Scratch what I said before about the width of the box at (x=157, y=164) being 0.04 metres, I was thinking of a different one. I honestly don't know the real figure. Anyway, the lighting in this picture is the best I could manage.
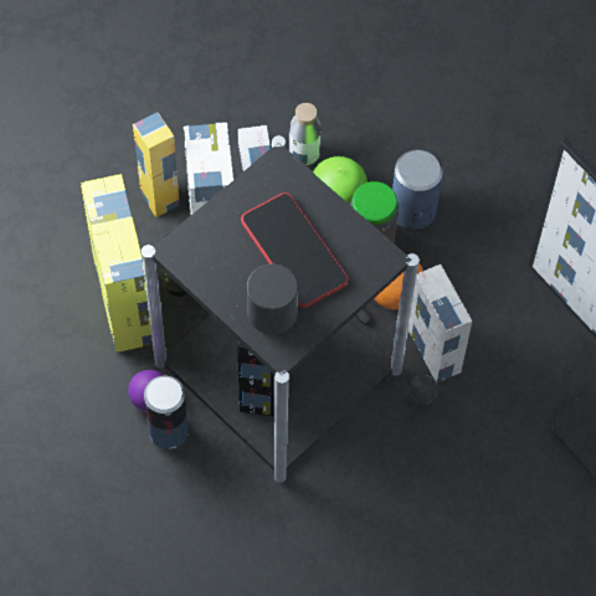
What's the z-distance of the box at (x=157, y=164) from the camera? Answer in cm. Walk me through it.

True span ≈ 5.7 cm
Opposite edges: (137, 166), (176, 162)
Span in the image = sqrt((176 - 137)^2 + (166 - 162)^2) = 39 px
Focal length ≈ 1980 px
Distance from the camera = focal length * true span / span in the image = 1980 * 5.7 / 39 = 289.4 cm
